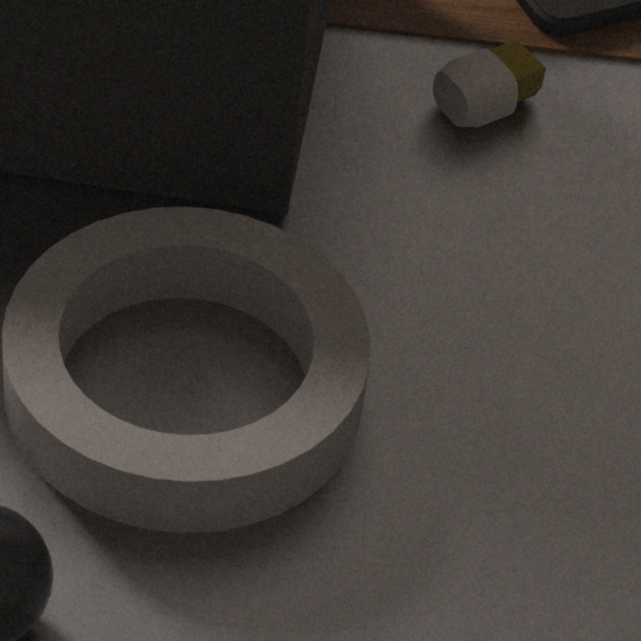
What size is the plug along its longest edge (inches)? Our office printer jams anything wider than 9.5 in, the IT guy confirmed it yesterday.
Maybe 1.5 in.
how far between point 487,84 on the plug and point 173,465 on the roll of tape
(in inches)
That's roughly 7.9 in.
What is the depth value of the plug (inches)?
About 29.2 in from the camera.
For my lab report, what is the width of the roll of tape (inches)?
I'd estimate 4.2 in.
